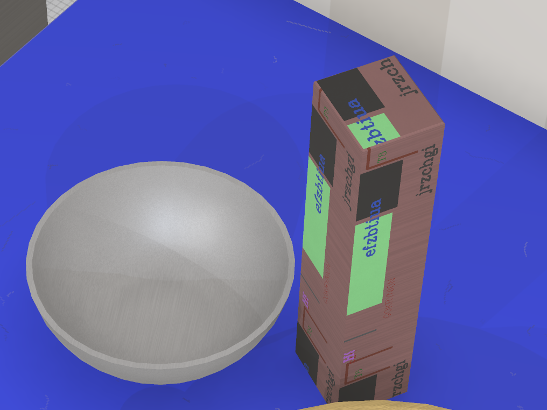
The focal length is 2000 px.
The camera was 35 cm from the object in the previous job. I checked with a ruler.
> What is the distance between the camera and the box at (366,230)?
Looks like 85.7 cm.
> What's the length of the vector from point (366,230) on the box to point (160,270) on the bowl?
Straight line: 18.3 cm.
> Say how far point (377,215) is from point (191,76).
My estimate is 28.1 cm.
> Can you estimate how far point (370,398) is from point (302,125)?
Approximately 18.9 cm.
